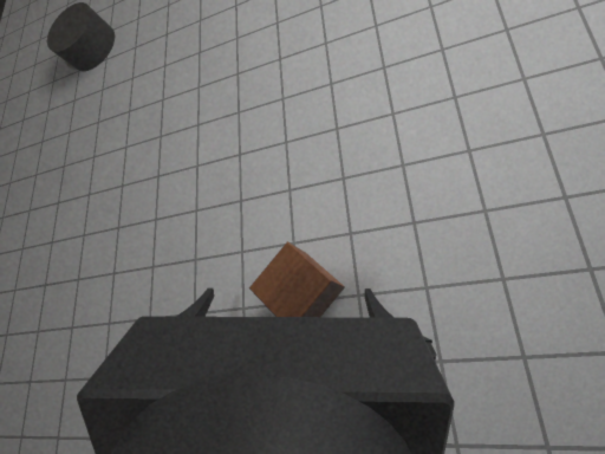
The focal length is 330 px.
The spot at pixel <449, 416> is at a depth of 7 centimetres.
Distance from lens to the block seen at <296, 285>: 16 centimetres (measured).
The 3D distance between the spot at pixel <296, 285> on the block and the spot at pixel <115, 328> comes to 15 centimetres.
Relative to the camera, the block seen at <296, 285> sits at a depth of 16 centimetres.
